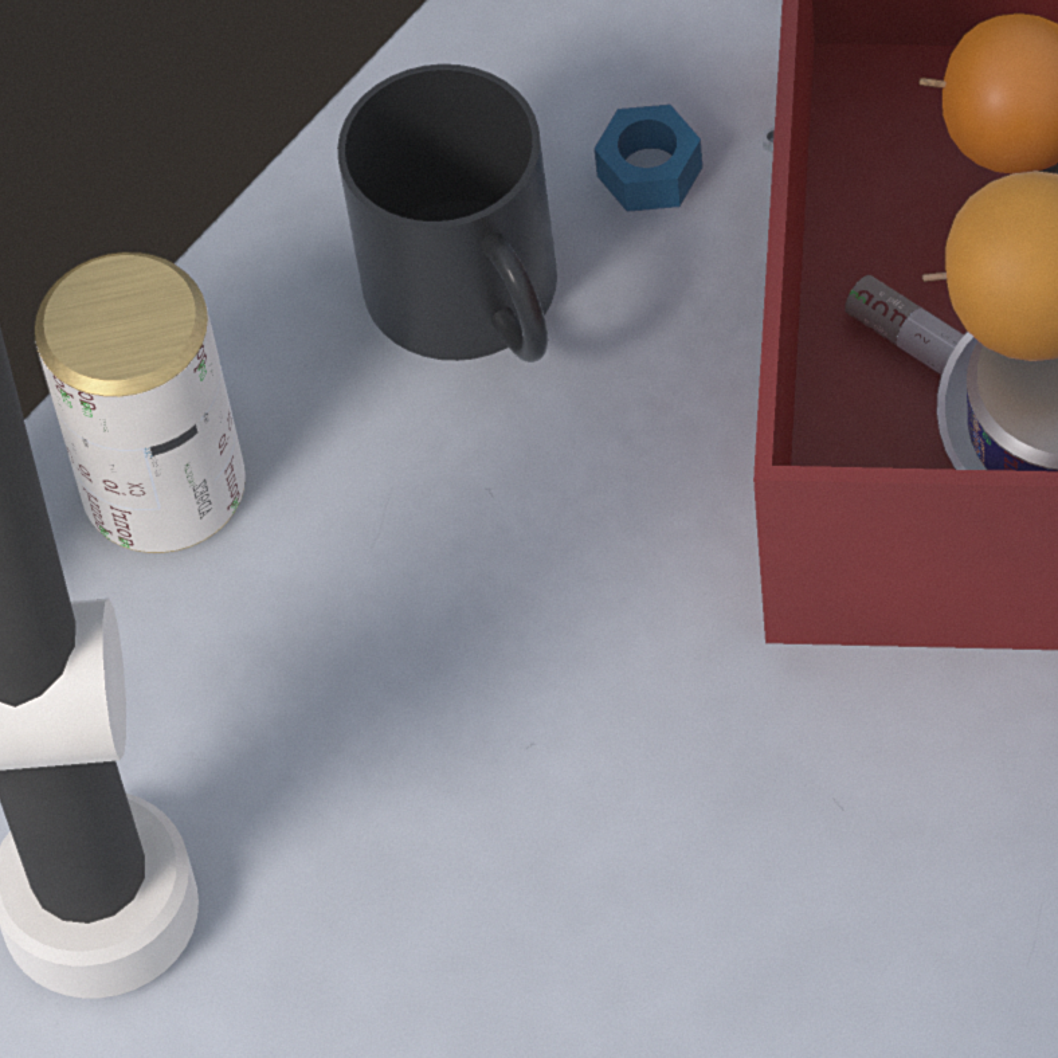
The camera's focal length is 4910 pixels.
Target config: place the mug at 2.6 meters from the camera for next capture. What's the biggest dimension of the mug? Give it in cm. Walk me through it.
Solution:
Depth ≈ 198.3 cm
Opposite edges: (428, 64), (466, 359)
Span in pixels = √((466 − 428)² + (359 − 64)²) = 297 px
Actual span = depth × span in pixels ÷ focal length = 198.3 × 297 ÷ 4910 = 12.0 cm
